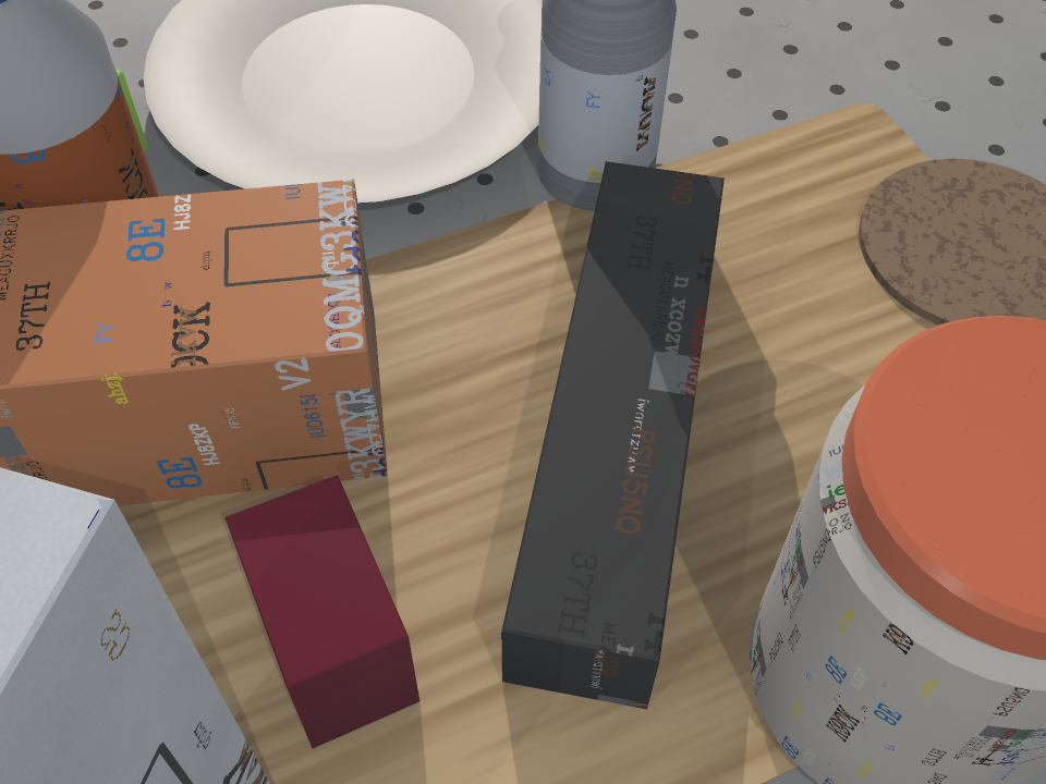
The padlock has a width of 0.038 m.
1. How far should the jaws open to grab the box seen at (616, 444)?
0.042 m
